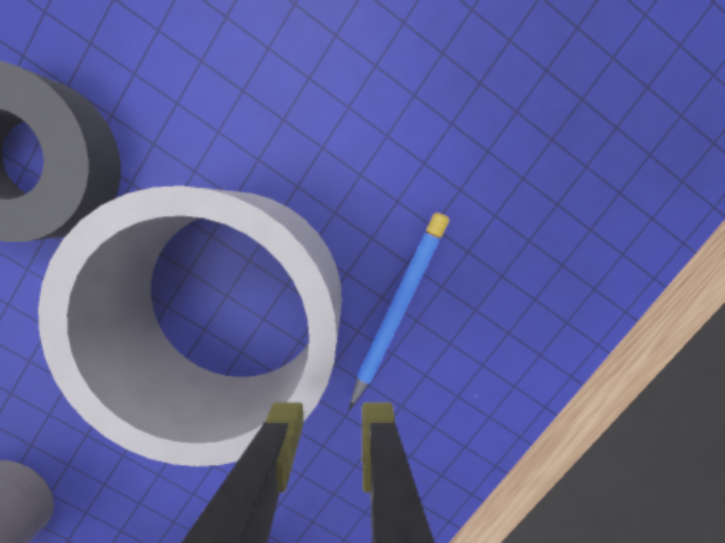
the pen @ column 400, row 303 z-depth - 158 millimetres.
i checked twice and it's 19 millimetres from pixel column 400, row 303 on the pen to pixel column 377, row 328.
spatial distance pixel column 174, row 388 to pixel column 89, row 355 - 37 millimetres.
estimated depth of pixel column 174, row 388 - 155 millimetres.
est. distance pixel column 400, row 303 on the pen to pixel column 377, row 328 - 19 millimetres.
